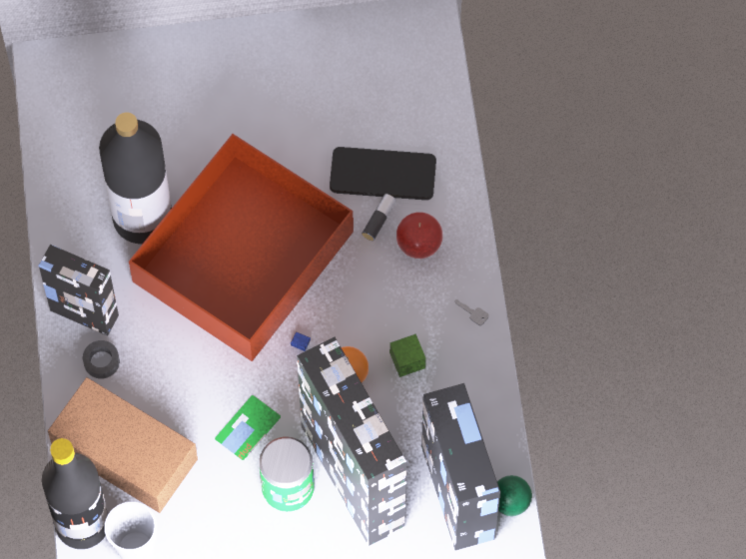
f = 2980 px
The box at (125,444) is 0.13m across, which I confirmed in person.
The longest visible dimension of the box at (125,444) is 0.24m.
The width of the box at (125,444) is 0.13m.
